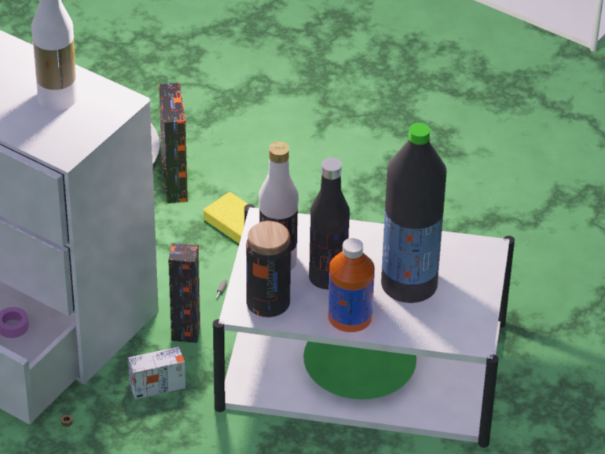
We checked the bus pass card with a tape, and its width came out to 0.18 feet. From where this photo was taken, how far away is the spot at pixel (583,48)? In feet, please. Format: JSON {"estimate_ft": 13.6}
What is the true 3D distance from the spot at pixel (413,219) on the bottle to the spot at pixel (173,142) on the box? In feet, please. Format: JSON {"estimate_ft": 2}
